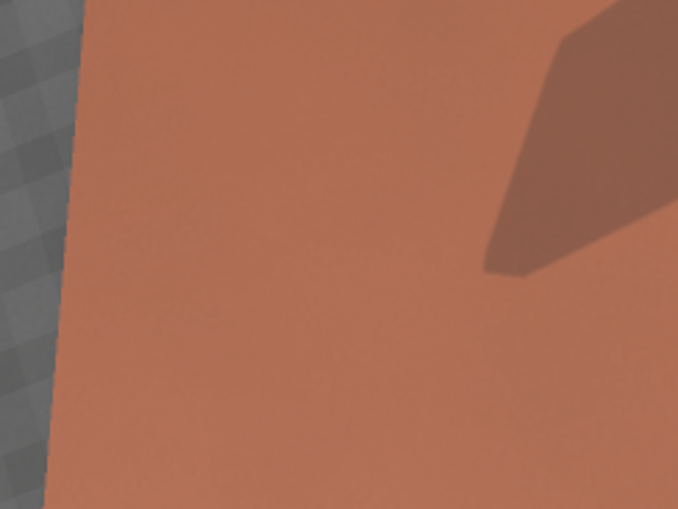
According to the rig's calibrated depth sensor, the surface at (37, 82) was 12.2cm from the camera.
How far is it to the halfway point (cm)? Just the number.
6.1
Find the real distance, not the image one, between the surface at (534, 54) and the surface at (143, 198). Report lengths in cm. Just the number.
3.5
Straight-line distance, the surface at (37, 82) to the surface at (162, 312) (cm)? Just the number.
2.5
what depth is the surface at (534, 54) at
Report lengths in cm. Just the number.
11.1
